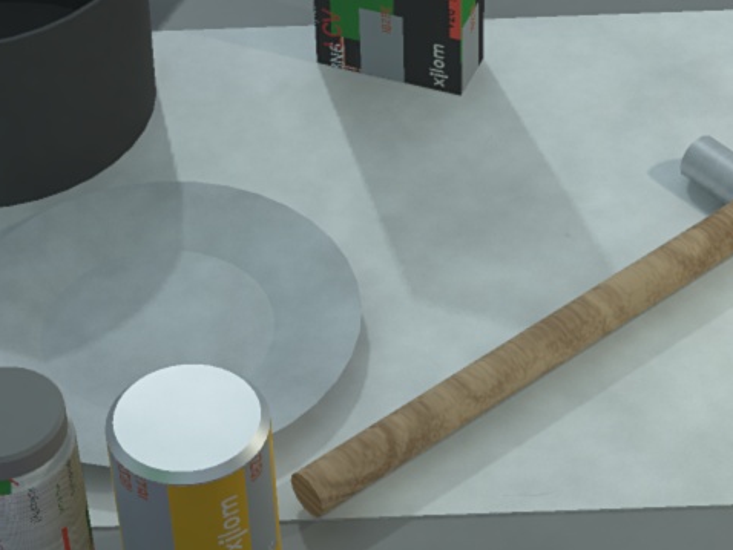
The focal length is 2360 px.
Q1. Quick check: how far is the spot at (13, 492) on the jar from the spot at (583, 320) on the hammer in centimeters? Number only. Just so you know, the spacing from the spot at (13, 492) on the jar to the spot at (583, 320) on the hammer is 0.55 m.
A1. 55

